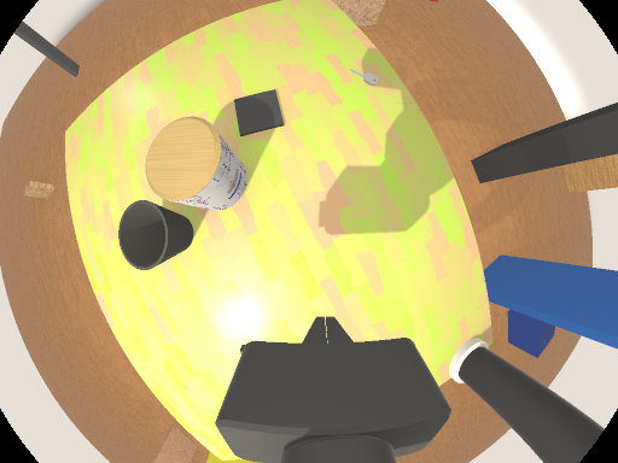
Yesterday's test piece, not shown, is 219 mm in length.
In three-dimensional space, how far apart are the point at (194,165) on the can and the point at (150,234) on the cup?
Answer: 141 mm
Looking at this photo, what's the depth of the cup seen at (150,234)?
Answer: 224 mm
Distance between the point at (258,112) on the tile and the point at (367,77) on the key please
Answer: 169 mm
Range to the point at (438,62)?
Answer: 1191 mm
